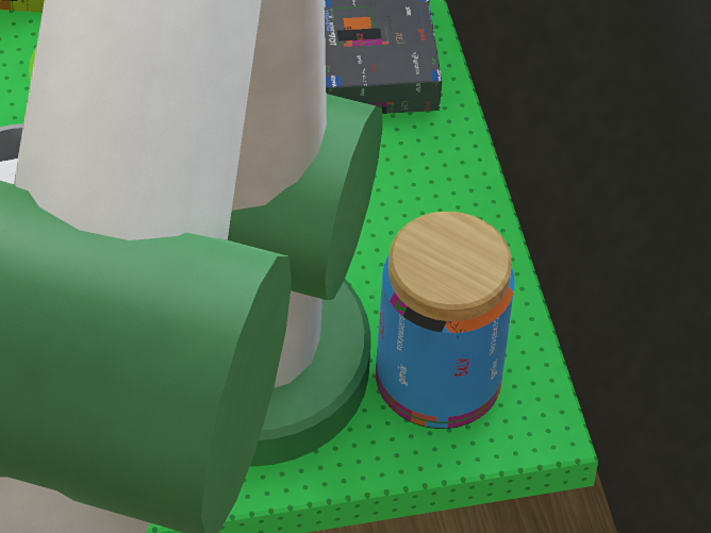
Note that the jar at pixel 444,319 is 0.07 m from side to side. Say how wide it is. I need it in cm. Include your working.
Physical size = 7.0 cm (as stated)
There's nothing to calculate: the width is 7.0 cm.
